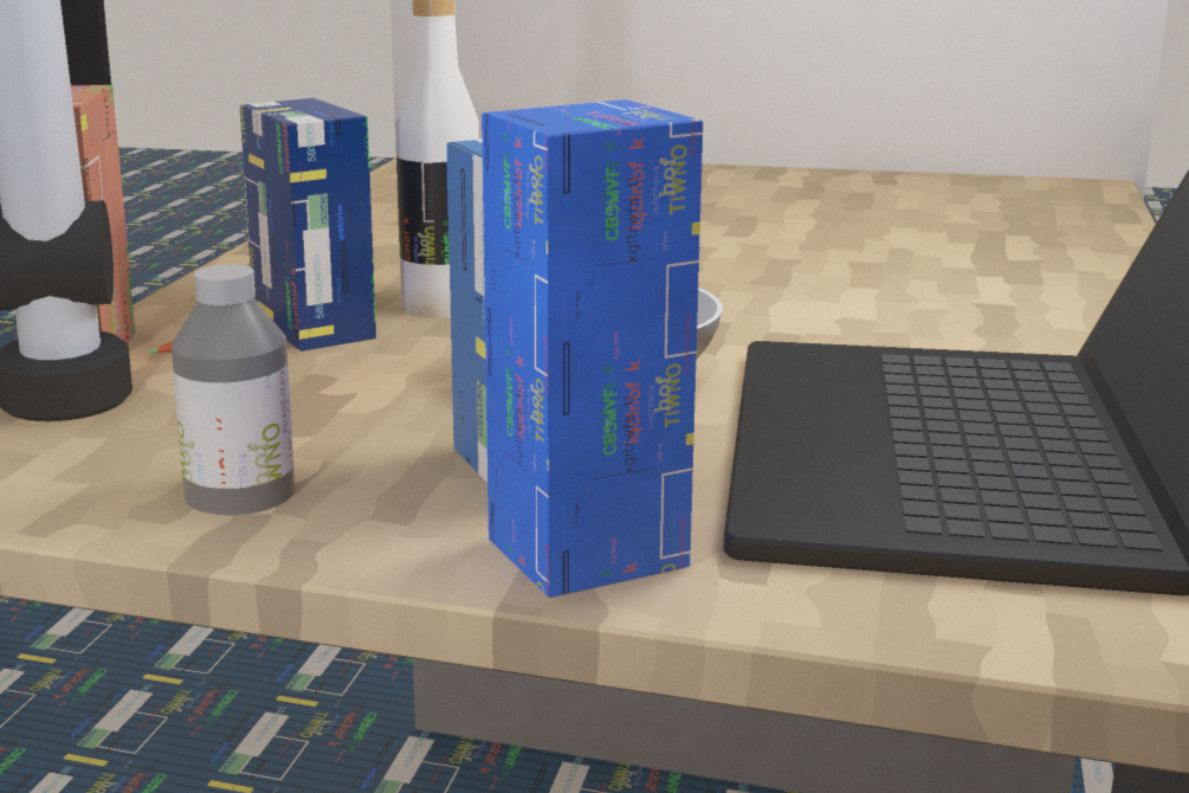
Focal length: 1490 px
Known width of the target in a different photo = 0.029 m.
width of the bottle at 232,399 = 0.06 m
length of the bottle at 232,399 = 0.13 m
